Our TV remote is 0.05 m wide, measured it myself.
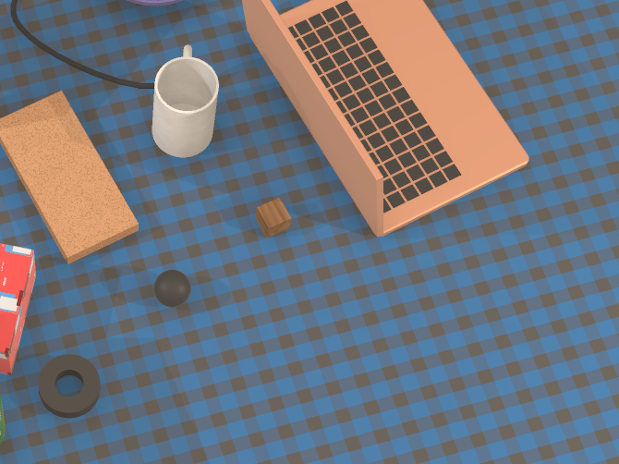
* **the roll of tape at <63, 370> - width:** 0.07 m
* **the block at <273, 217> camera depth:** 2.04 m
